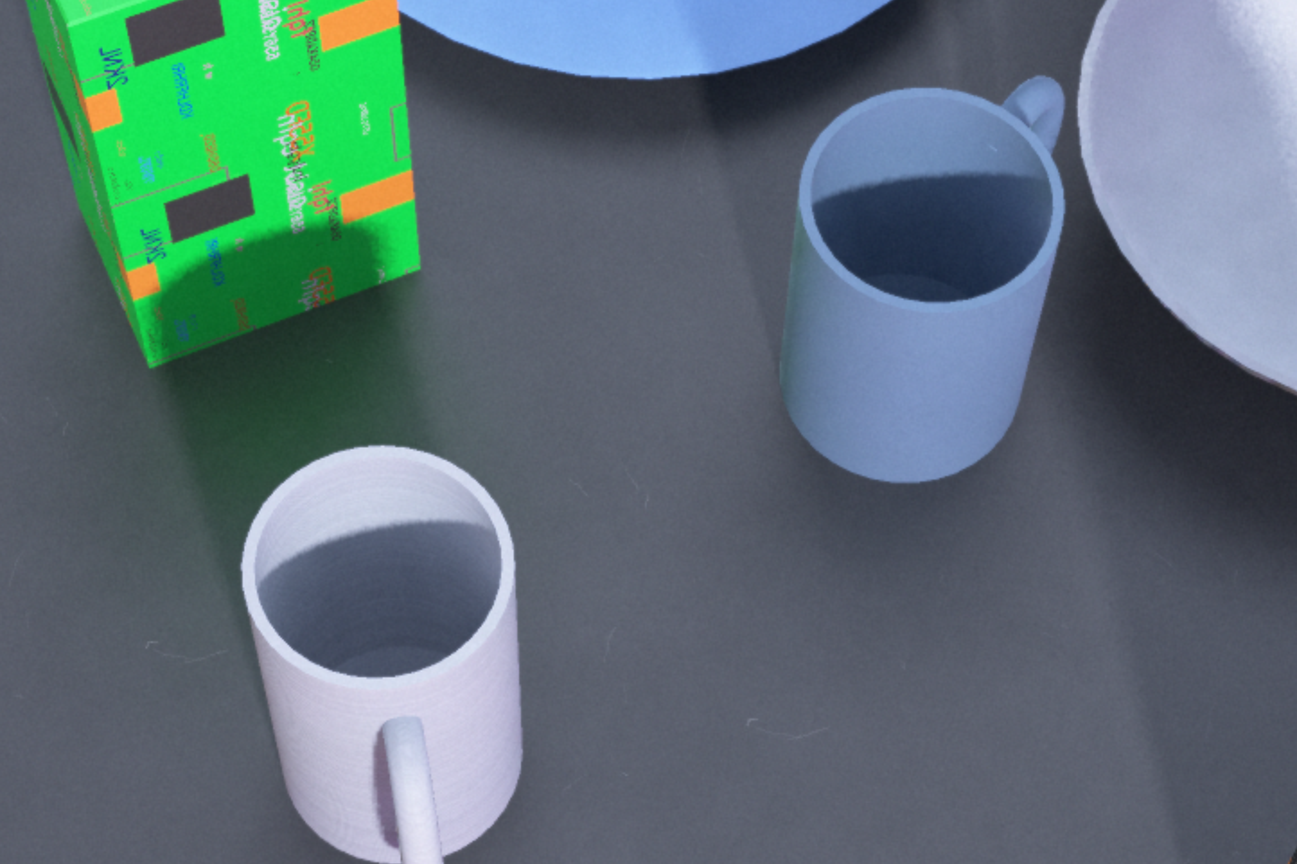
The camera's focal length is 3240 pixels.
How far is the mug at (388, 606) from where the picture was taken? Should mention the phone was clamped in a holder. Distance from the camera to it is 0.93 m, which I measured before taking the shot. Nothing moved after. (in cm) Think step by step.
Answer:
Depth ≈ 93.0 cm (your figure)
So the depth is 93.0 cm.
